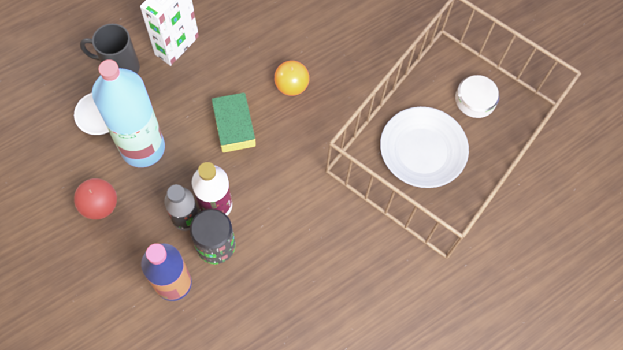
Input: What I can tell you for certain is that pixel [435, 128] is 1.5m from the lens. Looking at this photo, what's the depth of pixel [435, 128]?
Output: 1.5m.
